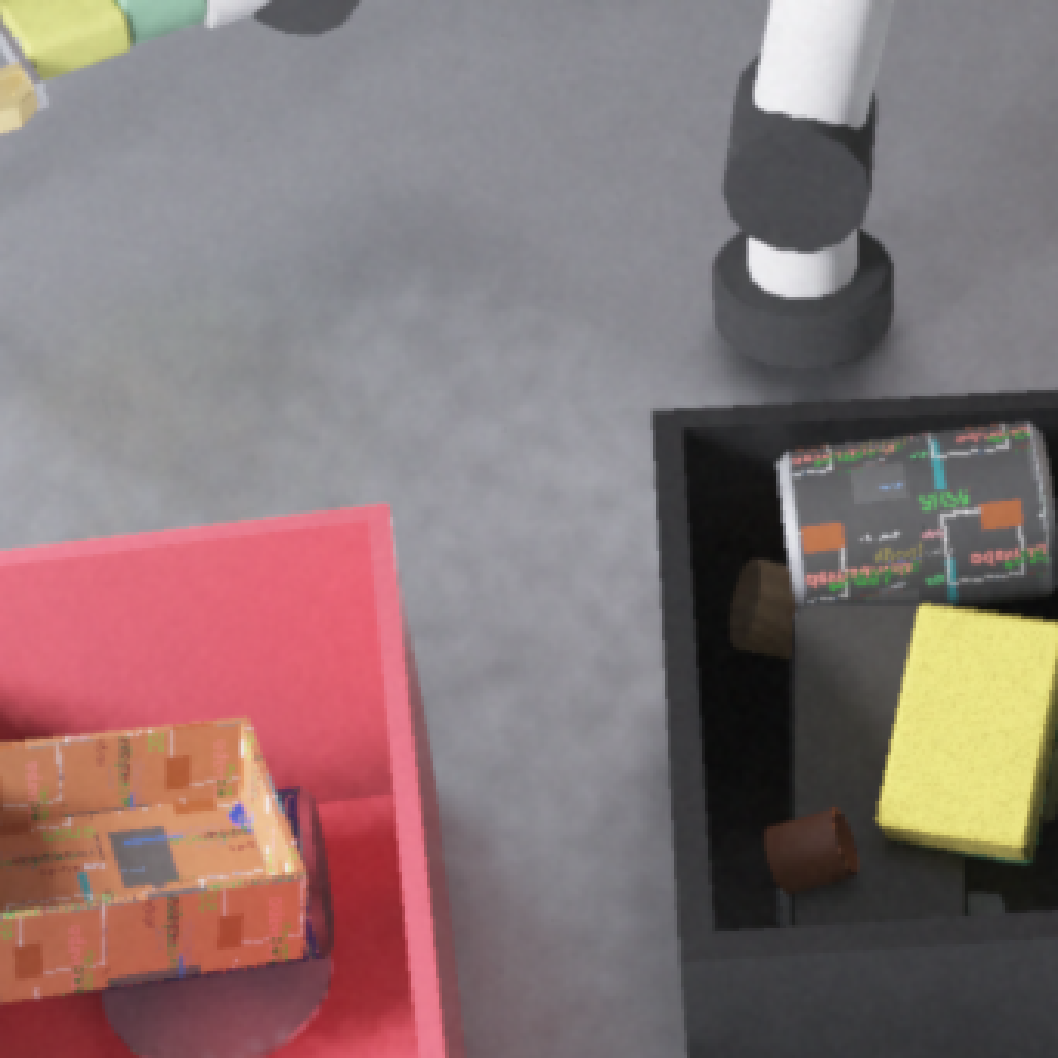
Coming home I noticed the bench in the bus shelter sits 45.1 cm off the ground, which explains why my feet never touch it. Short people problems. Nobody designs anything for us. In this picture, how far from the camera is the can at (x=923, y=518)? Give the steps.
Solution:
True span ≈ 6.9 cm
Edges: (909, 436), (930, 602)
Span in the image = √((930 - 909)² + (602 - 436)²) = 167 px
Focal length ≈ 2530 px
Depth = focal length × true span / span in the image = 2530 × 6.9 / 167 = 104.5 cm
